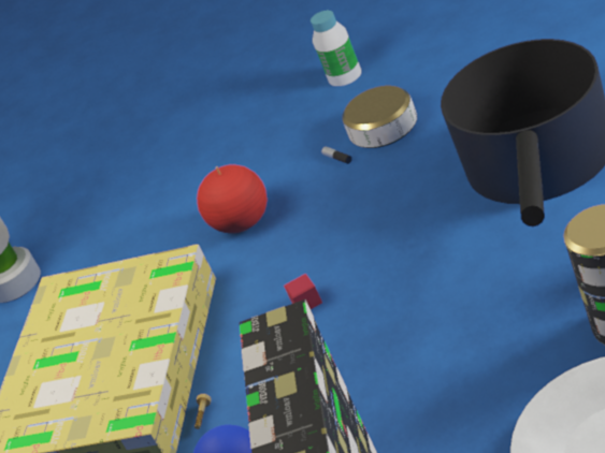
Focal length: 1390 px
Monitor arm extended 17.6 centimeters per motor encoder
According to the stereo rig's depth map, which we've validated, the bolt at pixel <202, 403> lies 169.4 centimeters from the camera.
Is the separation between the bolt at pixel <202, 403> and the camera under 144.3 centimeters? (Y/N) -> N
